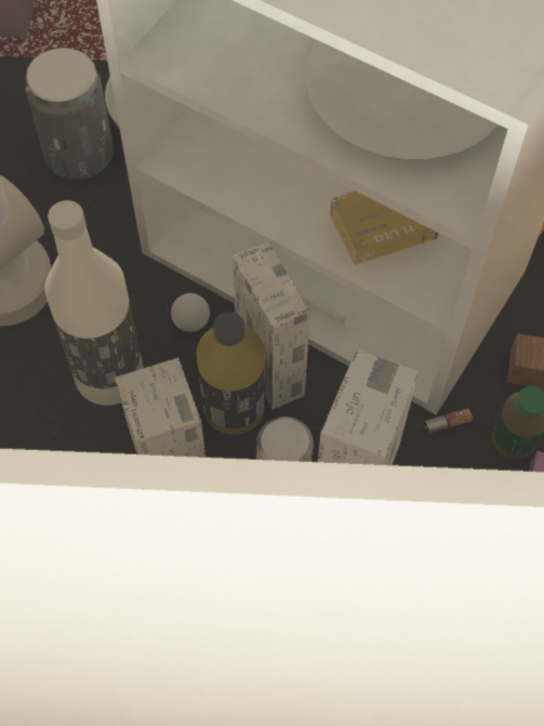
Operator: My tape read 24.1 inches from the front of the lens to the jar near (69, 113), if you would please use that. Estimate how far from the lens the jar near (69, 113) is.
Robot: 24.1 inches
